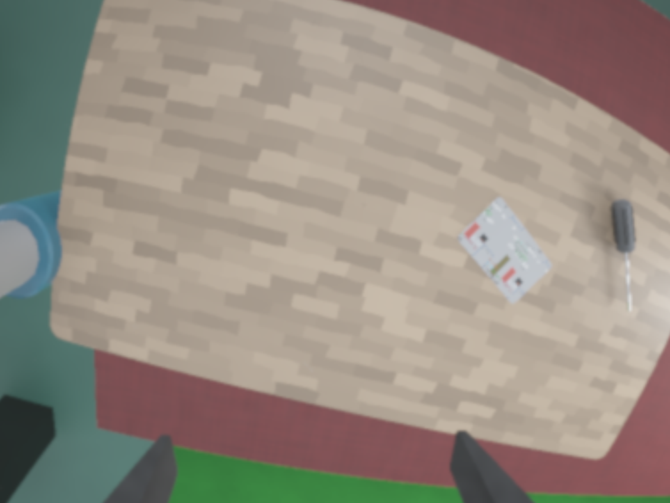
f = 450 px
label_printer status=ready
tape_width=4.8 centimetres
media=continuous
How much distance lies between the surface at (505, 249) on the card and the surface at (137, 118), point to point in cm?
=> The direct distance between the surface at (505, 249) on the card and the surface at (137, 118) works out to 33.3 centimetres.
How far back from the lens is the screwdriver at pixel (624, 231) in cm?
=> The z-distance from the camera to the screwdriver at pixel (624, 231) is 36.8 centimetres.
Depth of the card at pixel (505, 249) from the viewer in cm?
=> Seen from the camera, the card at pixel (505, 249) lies at a depth of 38.6 centimetres.
